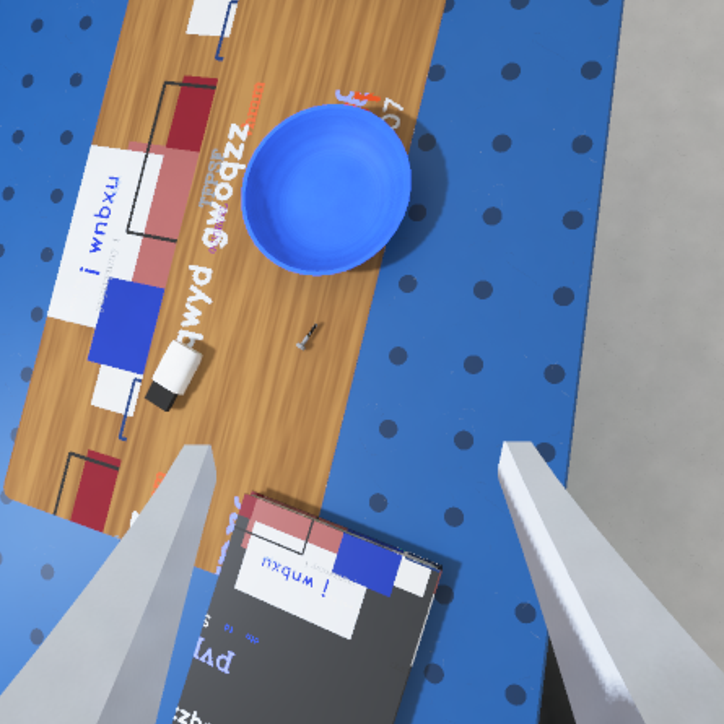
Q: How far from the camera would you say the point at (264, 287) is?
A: About 379 mm.
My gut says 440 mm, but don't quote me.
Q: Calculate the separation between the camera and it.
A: About 379 mm.
